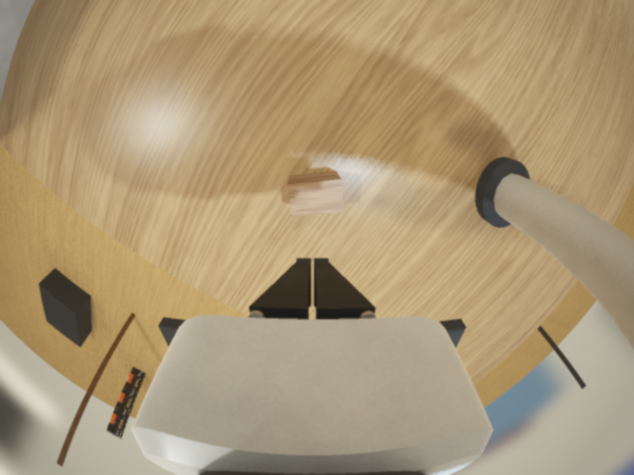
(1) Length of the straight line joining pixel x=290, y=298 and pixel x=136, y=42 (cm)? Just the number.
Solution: 29.8
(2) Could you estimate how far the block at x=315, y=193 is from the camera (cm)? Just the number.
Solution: 21.9
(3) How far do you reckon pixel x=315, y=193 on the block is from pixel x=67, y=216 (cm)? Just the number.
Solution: 182.6
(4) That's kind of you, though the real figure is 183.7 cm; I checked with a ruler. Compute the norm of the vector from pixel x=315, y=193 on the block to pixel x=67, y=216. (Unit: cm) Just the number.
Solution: 183.7
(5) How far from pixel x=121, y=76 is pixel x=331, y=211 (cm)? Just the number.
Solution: 27.4
